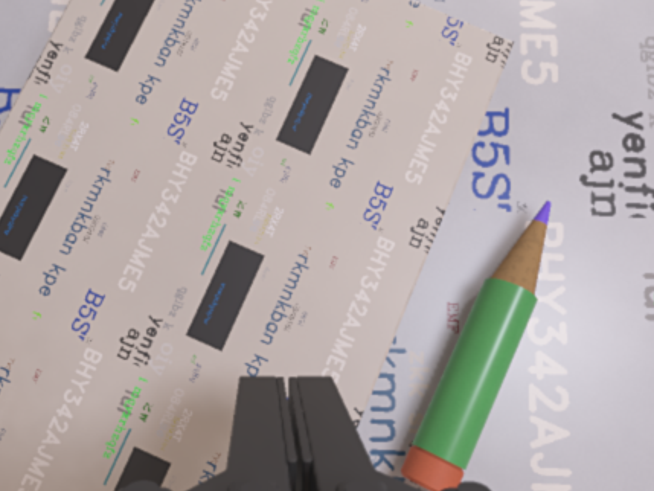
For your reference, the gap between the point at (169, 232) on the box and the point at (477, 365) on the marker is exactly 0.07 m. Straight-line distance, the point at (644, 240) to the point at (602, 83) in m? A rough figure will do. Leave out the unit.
0.04
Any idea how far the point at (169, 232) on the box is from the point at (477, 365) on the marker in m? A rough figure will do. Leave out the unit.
0.07
